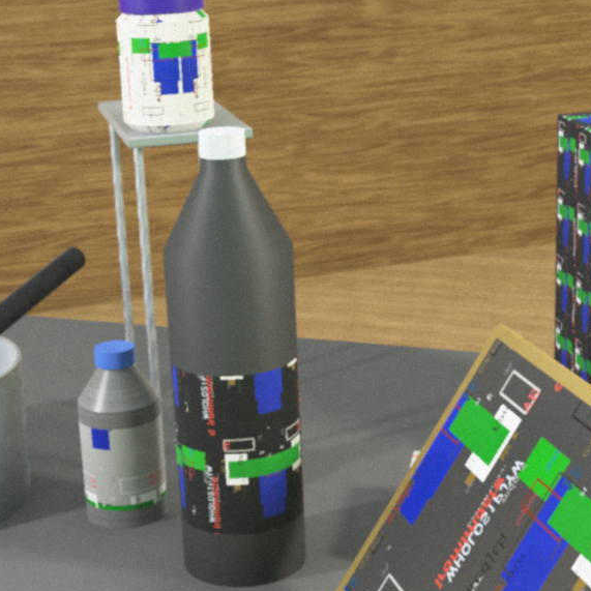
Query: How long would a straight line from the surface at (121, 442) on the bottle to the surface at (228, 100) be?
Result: 3.376 meters
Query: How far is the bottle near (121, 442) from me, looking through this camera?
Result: 1.12 meters
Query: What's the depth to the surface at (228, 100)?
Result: 4.427 meters
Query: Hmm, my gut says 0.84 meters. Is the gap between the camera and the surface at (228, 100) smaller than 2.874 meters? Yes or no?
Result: no
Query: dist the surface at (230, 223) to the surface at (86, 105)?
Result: 3.387 meters
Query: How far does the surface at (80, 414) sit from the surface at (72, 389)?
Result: 0.321 meters
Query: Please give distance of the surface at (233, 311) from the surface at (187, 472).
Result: 0.127 meters
